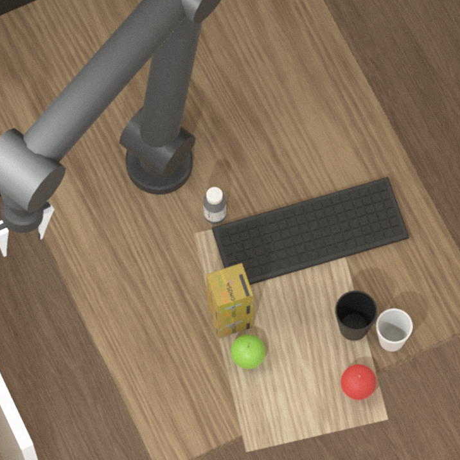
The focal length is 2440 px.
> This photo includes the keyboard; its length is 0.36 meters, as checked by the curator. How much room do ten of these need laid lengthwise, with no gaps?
3.6 meters.
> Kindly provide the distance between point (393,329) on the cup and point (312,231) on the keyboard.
Around 0.25 meters.
